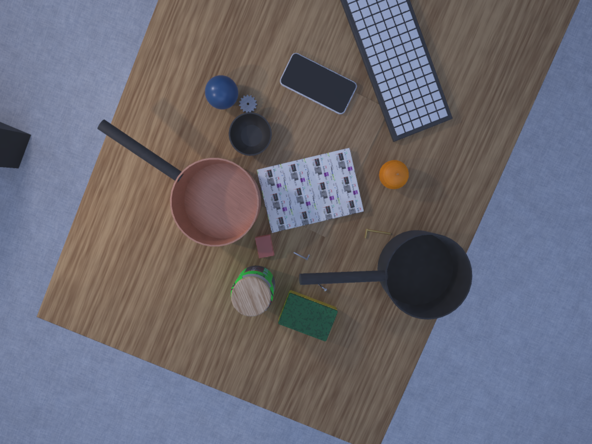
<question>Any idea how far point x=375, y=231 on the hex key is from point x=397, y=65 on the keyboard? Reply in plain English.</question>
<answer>About 34.6 cm.</answer>
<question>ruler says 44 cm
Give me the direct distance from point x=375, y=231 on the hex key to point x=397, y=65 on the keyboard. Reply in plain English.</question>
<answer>No need to estimate: it's 44 cm.</answer>
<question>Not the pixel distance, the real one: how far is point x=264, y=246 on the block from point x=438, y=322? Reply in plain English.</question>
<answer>Straight line: 137.7 cm.</answer>
